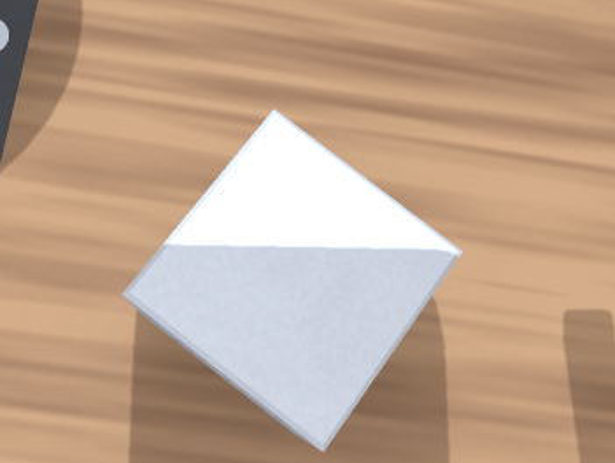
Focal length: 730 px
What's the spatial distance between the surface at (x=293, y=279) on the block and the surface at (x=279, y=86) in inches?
2.1 inches.
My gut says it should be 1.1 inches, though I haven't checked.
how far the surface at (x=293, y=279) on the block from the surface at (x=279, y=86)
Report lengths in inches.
2.1 inches.
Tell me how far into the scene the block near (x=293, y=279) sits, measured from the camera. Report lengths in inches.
3.9 inches.
